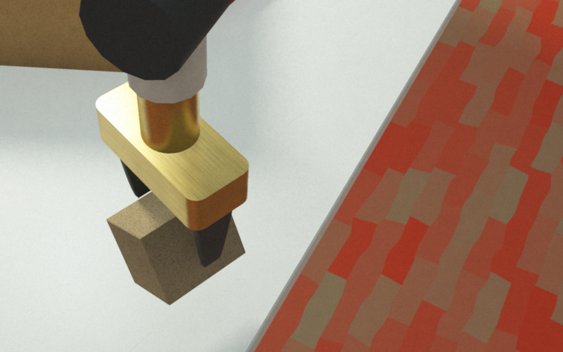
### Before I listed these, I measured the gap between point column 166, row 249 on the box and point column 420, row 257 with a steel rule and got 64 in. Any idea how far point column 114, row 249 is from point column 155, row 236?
8.7 in.

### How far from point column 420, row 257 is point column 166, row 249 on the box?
64 in.

